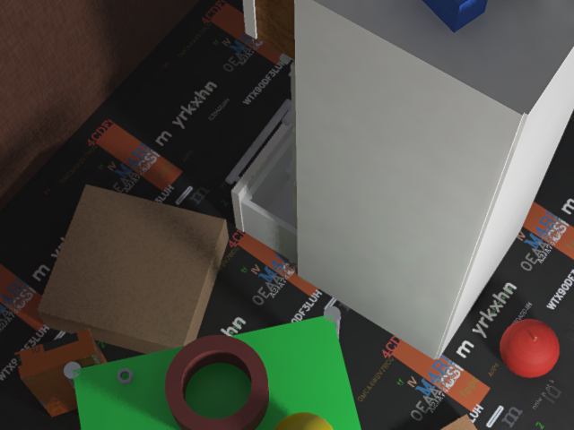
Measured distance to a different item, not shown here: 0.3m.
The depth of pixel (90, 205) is 1.6m.
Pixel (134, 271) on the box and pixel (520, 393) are 0.5m apart.
